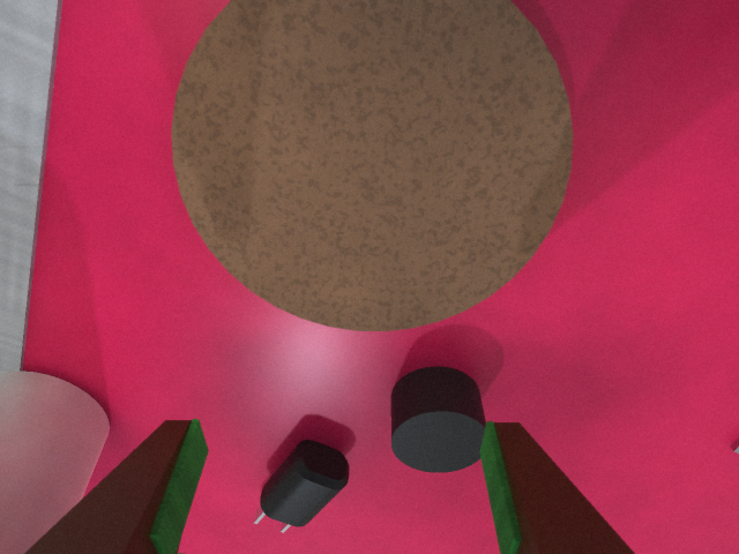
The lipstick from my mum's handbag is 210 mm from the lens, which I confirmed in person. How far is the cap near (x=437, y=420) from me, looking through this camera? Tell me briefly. Its depth is about 154 mm.
